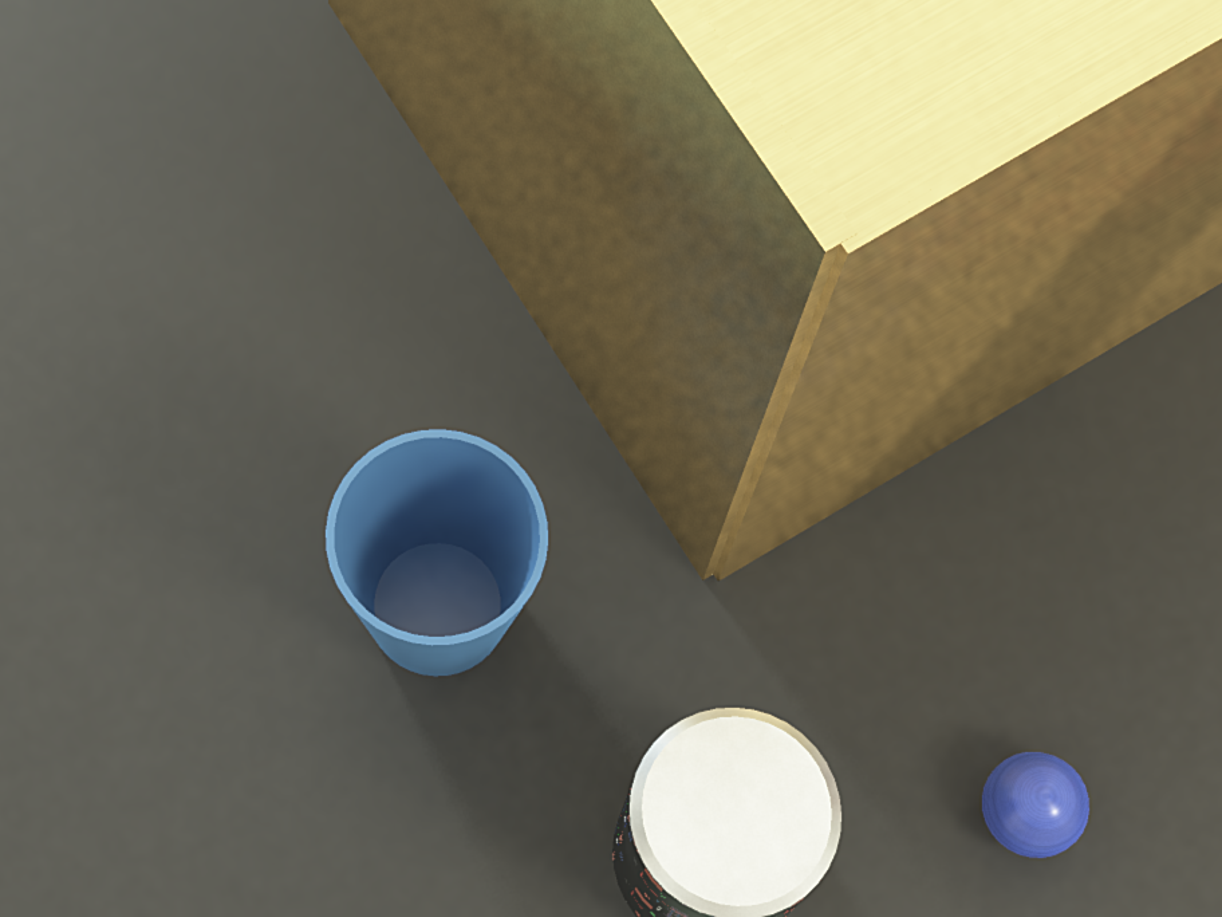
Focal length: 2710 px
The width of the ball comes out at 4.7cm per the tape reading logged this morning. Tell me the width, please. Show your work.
Real size = 4.7 cm (as stated)
There's nothing to calculate: the width is 4.7 cm.
